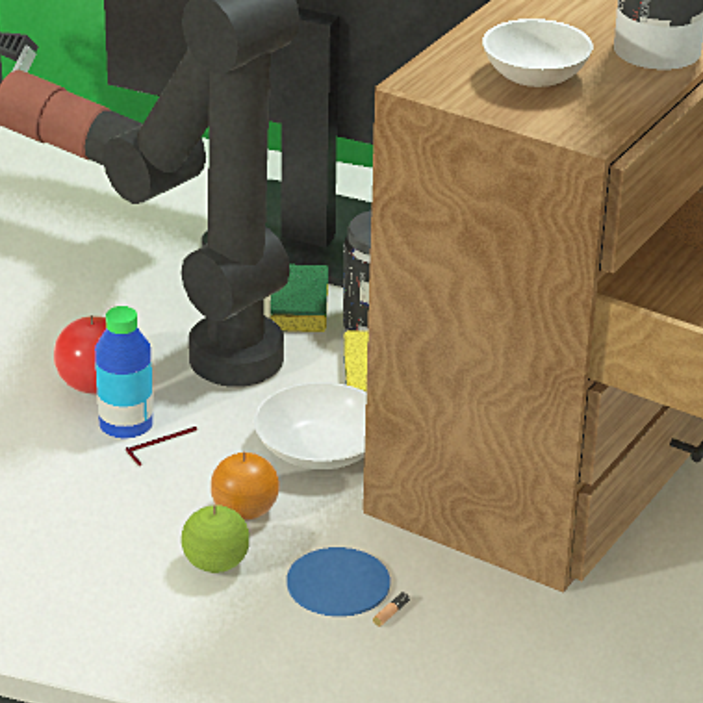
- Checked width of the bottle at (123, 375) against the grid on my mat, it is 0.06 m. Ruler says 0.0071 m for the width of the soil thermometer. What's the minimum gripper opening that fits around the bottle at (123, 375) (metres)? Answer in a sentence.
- That's given as 0.06 m.
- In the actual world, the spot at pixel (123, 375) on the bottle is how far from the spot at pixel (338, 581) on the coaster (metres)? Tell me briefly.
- 0.36 m
